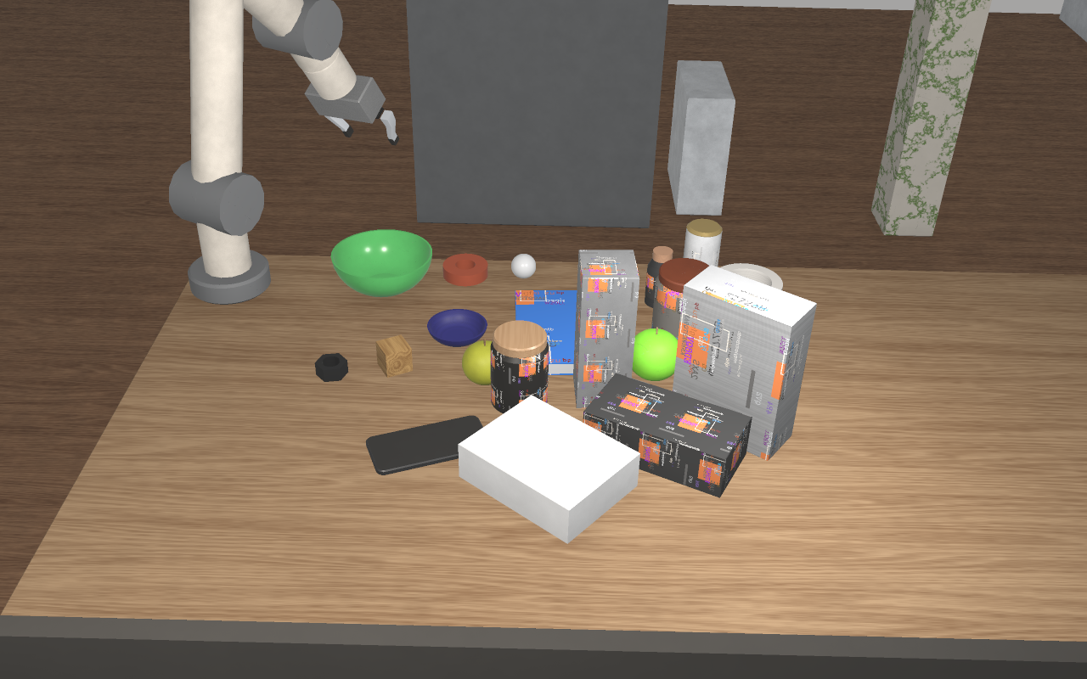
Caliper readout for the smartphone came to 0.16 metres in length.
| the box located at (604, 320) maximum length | 0.18 metres. |
